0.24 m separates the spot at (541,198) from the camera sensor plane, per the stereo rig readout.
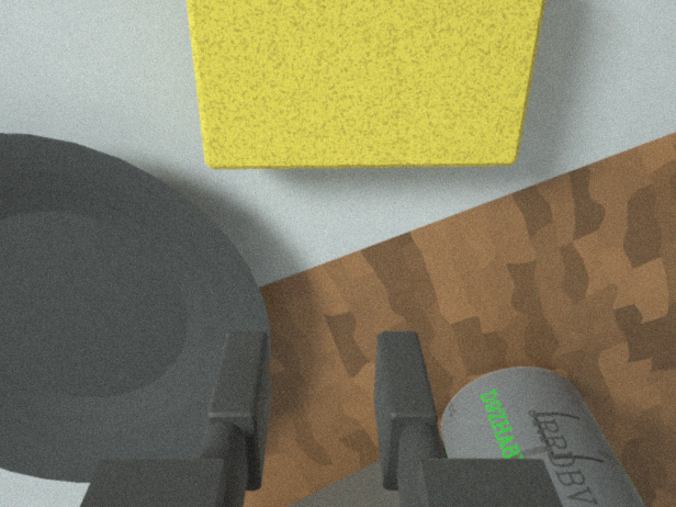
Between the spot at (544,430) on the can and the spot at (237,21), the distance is 0.21 m.
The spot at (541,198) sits 0.24 m from the camera.
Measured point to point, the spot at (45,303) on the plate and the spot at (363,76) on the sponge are 0.18 m apart.
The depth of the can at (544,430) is 0.25 m.
